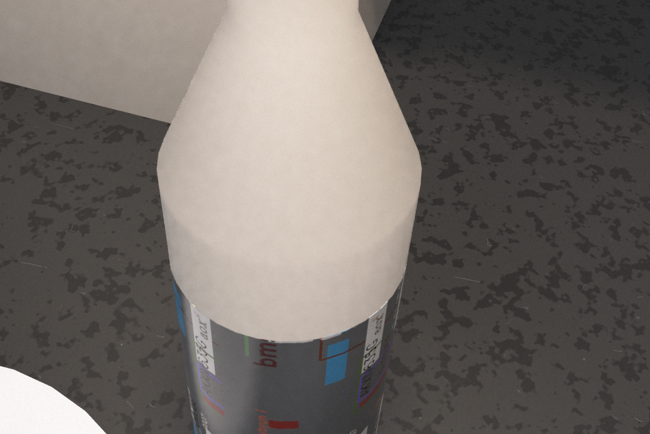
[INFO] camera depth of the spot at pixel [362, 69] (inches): 8
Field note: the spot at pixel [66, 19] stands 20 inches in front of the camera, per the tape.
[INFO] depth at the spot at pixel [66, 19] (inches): 20
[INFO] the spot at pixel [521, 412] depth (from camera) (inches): 16
